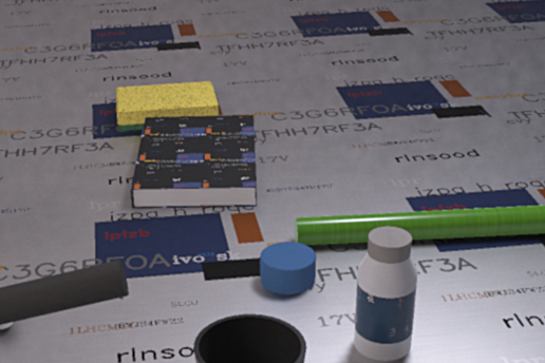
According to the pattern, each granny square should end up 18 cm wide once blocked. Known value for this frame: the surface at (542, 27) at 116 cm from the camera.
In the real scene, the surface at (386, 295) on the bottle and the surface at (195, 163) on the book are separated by 28 cm, point to point.
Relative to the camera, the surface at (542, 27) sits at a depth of 116 cm.
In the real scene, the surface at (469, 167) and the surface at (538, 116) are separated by 13 cm, point to point.
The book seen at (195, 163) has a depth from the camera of 80 cm.
